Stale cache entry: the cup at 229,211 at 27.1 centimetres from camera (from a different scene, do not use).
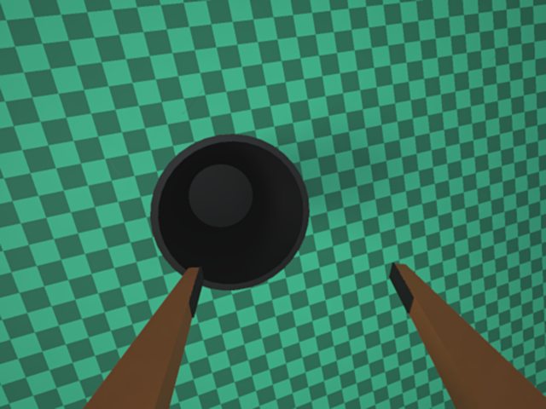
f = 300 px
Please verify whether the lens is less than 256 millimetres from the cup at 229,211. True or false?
true

